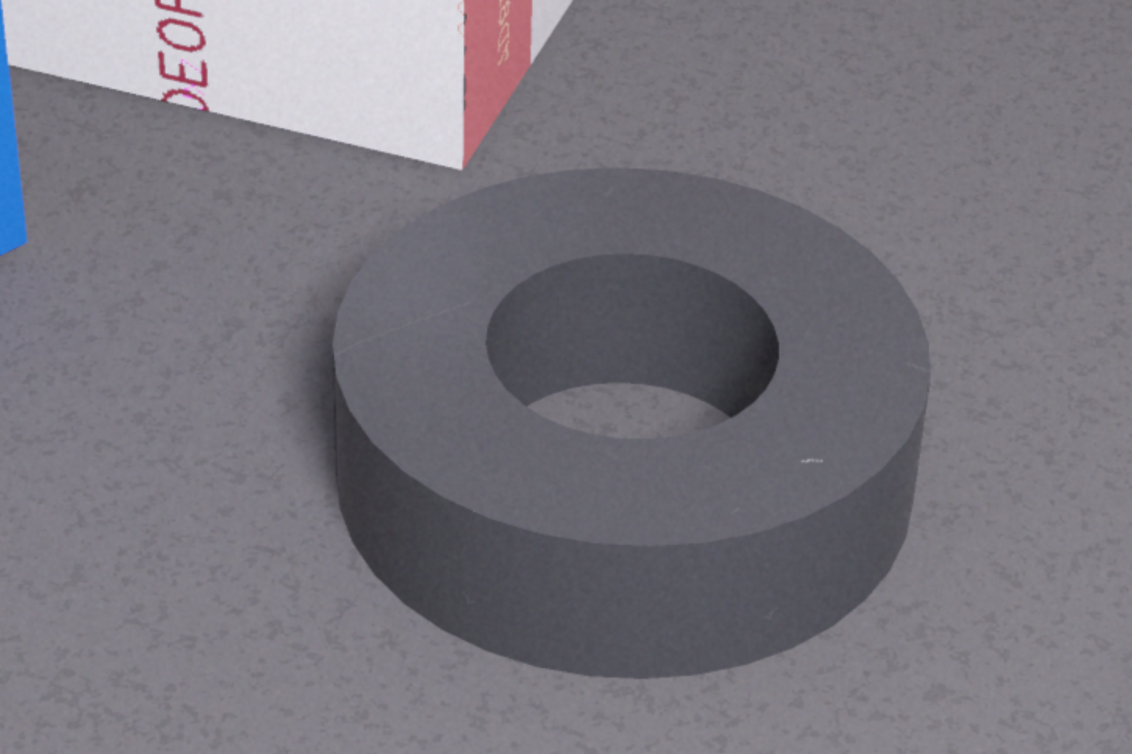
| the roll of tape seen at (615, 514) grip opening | 6.3cm |
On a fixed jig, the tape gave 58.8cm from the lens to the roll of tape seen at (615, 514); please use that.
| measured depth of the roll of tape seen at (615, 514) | 58.8cm |
